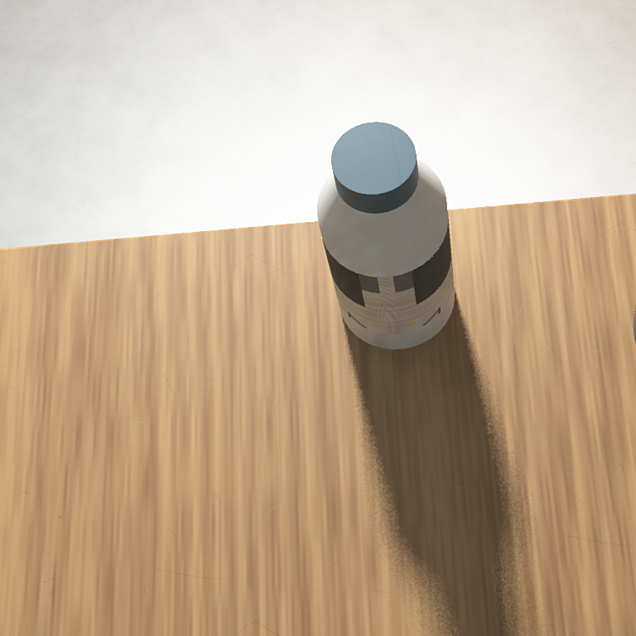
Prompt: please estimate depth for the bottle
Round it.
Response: 19 inches

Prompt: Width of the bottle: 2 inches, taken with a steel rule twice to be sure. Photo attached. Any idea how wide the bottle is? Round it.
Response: 2 inches

